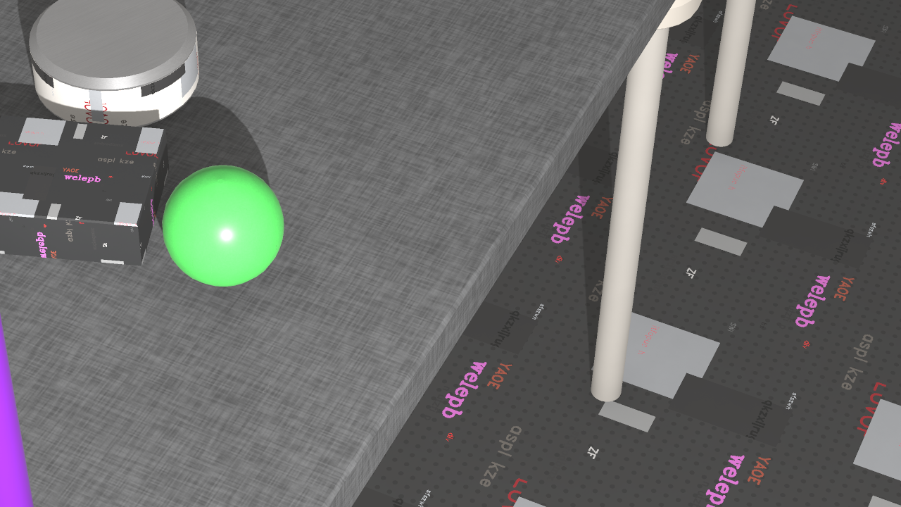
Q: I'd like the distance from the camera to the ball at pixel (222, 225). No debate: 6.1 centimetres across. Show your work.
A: Actual size ~ 6.1 cm, as given
Opposite edges: (168, 250), (277, 200)
Apparent size = sqrt((277 - 168)**2 + (250 - 200)**2) = 120 px
Focal length ~ 2100 px
Distance from the camera = focal length * actual size / apparent size = 2100 * 6.1 / 120 = 106.8 cm
